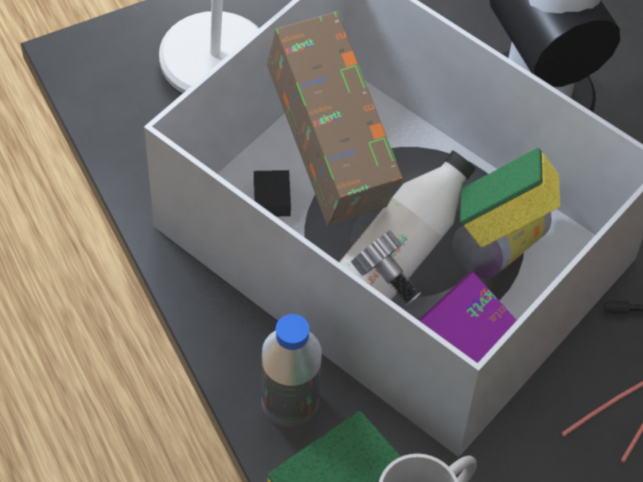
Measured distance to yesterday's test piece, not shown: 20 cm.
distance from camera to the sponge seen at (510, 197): 150 cm.
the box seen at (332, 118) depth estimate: 149 cm.
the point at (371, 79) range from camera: 178 cm.
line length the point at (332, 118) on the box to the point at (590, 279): 30 cm.
